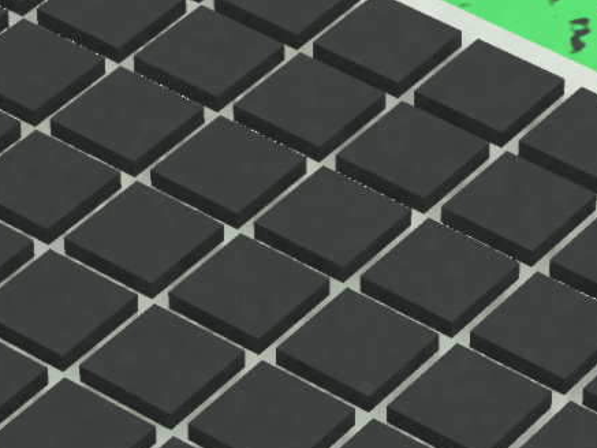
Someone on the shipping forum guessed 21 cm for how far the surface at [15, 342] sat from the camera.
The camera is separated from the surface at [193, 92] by 58 cm.
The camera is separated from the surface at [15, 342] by 54 cm.
